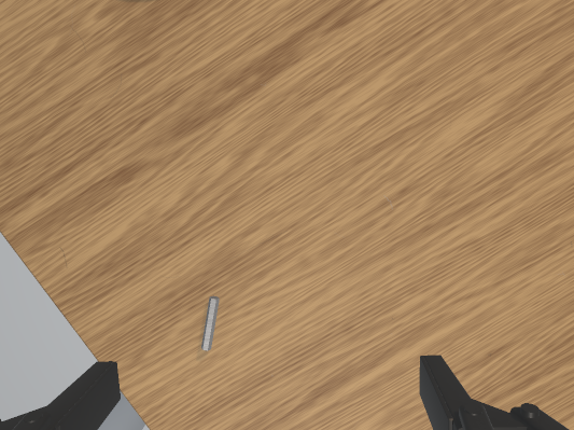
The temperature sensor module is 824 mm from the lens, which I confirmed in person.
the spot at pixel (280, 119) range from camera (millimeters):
273
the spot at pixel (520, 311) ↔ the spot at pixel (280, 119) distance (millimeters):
188
